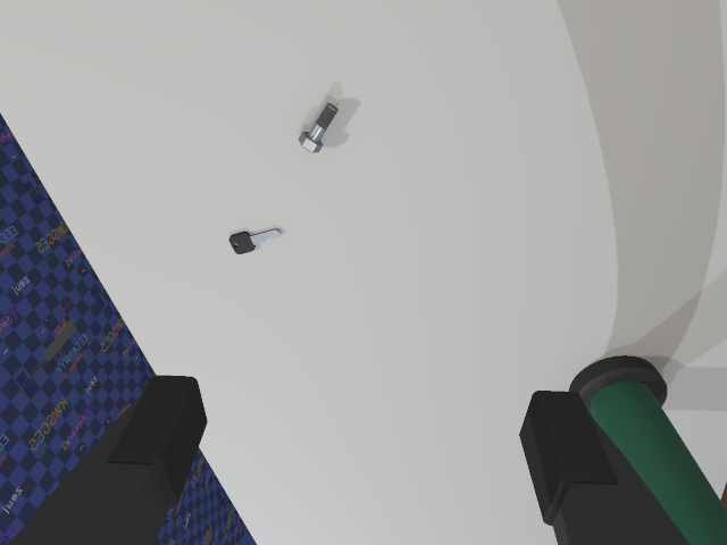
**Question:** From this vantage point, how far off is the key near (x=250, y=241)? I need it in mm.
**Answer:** about 411 mm

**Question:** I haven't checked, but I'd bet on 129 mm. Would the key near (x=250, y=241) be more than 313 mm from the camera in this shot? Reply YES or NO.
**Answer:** YES

